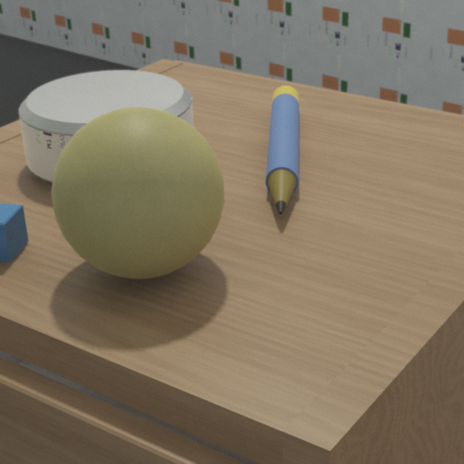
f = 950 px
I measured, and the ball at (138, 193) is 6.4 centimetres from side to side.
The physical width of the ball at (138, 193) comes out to 6.4 centimetres.
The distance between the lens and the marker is 45.7 centimetres.
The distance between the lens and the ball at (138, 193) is 33.9 centimetres.
